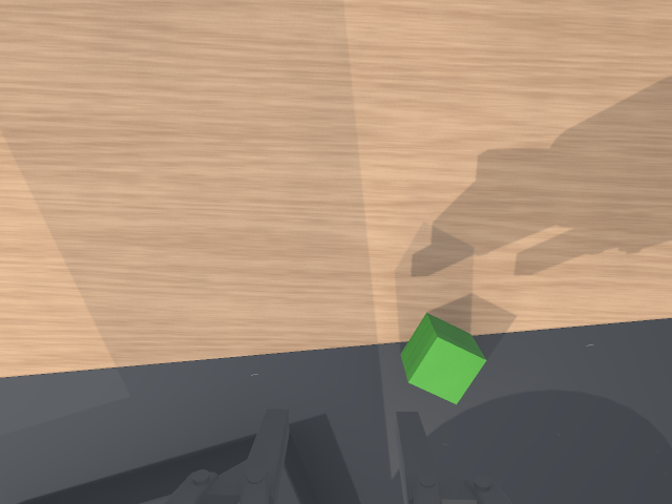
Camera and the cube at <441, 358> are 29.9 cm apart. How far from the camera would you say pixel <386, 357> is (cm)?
The depth is 33.7 cm.

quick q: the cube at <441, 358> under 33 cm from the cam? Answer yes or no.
yes

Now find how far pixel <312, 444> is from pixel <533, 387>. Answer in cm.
16.1 cm

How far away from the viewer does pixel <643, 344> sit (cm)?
The camera is 33.7 cm from pixel <643, 344>.

